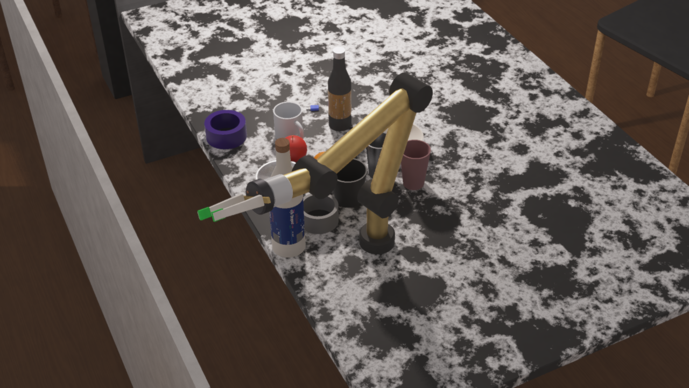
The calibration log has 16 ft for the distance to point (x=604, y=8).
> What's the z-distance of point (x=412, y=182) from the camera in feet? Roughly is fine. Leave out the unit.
9
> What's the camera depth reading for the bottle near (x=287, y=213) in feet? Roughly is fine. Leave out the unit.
8
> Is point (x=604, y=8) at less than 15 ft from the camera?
No
